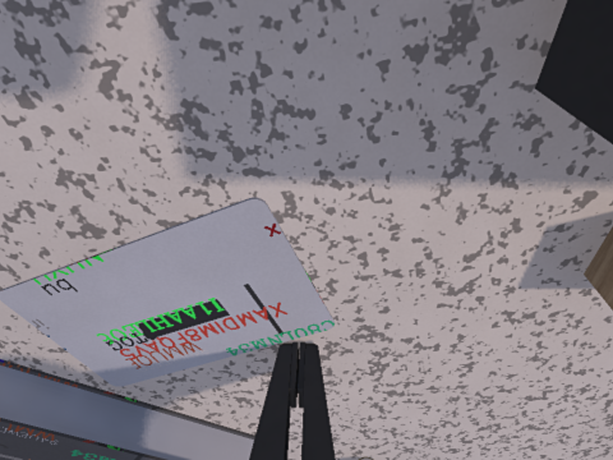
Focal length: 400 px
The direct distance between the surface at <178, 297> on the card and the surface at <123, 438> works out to 0.067 m.
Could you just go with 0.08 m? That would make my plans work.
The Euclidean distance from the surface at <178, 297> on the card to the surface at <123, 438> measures 0.067 m.
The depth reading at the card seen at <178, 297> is 0.117 m.
